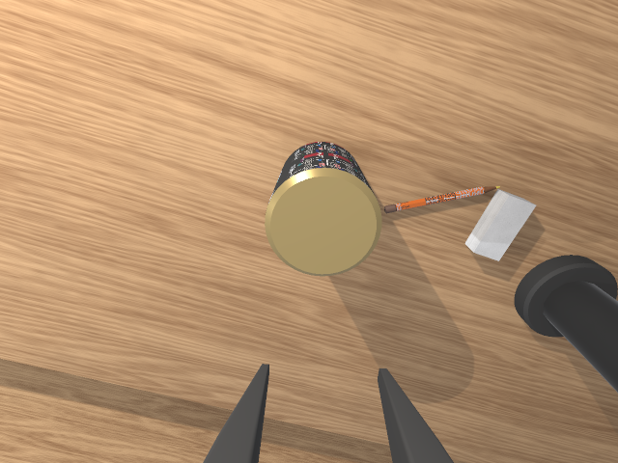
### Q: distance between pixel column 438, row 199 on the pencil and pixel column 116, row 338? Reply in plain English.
Straight-line distance, pixel column 438, row 199 on the pencil to pixel column 116, row 338: 0.38 m.

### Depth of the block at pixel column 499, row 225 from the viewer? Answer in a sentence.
The block at pixel column 499, row 225 sits 0.3 m from the camera.

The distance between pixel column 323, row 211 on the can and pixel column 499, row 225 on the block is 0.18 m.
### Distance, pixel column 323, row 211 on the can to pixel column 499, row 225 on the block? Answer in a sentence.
The Euclidean distance from pixel column 323, row 211 on the can to pixel column 499, row 225 on the block measures 0.18 m.

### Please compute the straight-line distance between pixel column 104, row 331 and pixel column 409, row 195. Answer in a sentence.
In the real scene, pixel column 104, row 331 and pixel column 409, row 195 are separated by 0.35 m, point to point.

